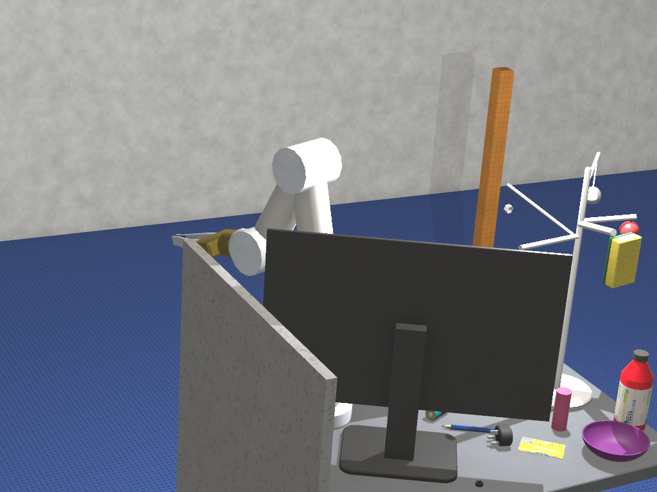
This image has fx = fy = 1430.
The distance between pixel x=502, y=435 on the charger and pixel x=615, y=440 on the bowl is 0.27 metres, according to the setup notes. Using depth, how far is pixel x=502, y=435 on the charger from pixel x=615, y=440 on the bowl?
0.27 metres.

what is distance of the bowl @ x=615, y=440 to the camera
3.19 metres.

